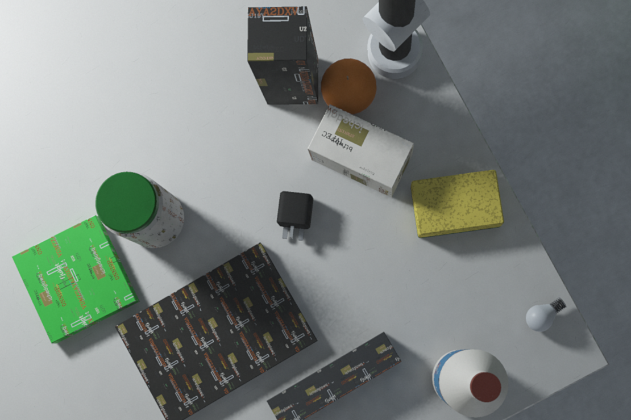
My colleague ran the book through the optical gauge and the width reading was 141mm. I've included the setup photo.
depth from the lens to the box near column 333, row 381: 1082mm
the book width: 141mm
